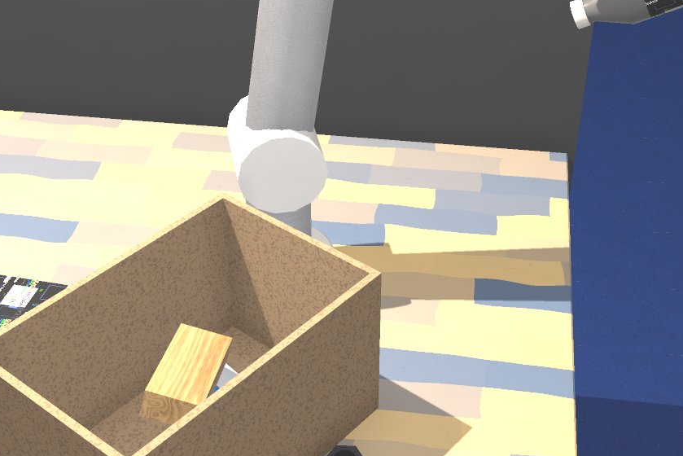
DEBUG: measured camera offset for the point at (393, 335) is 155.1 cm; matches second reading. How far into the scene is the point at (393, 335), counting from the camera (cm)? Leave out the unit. 155.1
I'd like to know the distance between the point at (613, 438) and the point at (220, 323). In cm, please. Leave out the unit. 170.1
